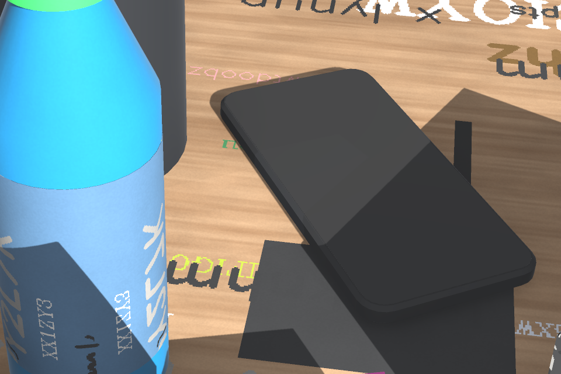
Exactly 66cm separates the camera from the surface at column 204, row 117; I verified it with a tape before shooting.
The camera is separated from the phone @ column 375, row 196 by 59.2cm.
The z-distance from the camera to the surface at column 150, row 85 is 42.5cm.
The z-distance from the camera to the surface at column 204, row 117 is 66cm.
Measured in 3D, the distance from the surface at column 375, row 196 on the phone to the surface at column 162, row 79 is 11.7cm.
